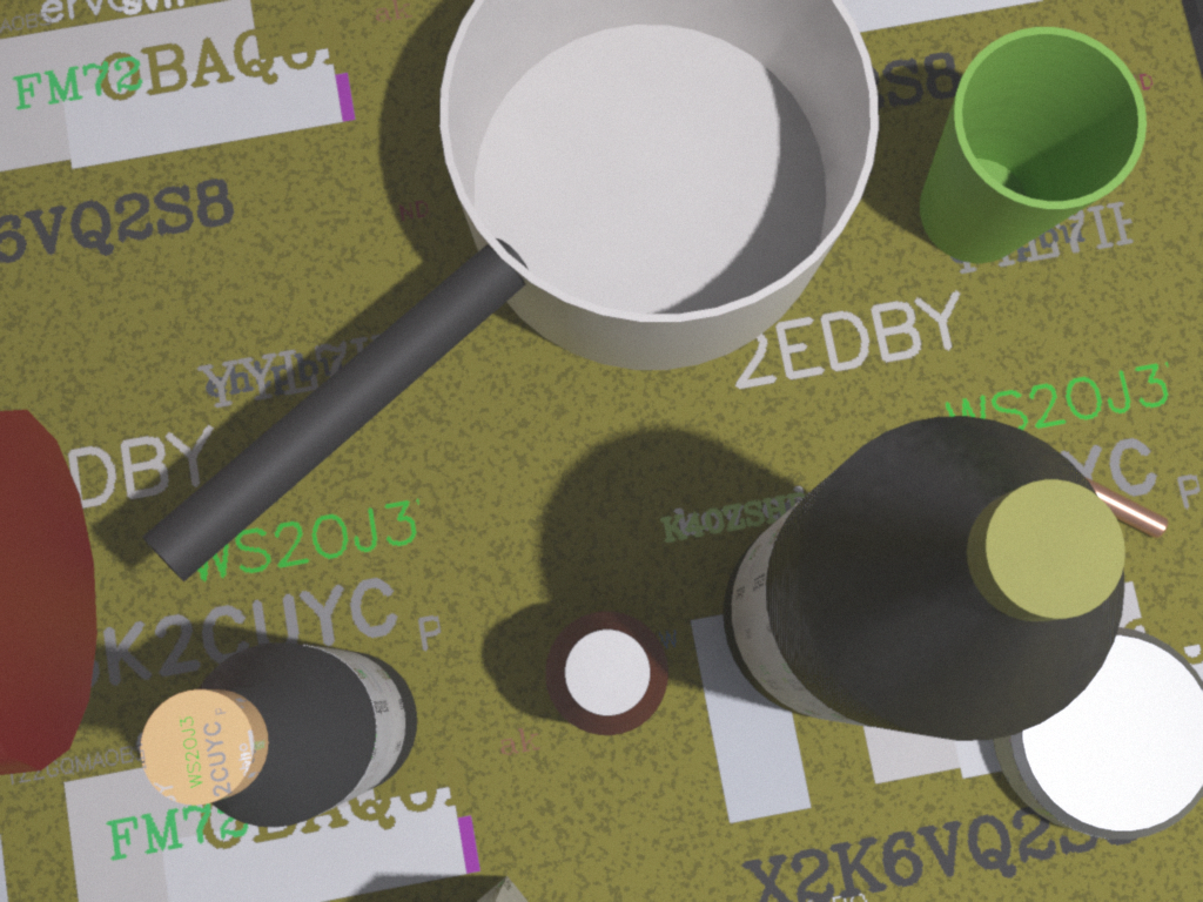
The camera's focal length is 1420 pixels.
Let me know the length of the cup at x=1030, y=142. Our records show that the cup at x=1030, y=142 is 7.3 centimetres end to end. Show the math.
True size ≈ 7.3 cm (as stated)
So the length is 7.3 cm.
